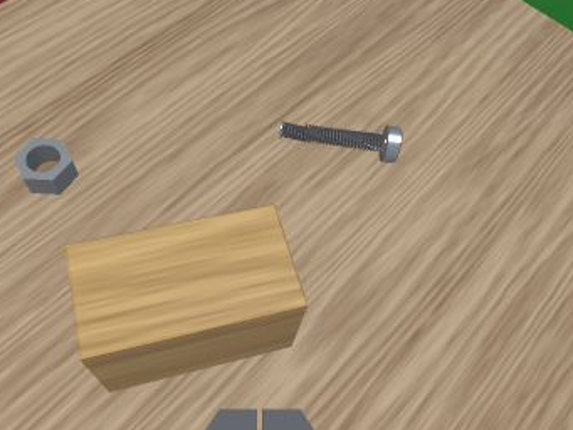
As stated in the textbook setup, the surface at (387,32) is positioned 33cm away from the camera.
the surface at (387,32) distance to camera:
33cm
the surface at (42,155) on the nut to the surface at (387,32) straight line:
20.9cm
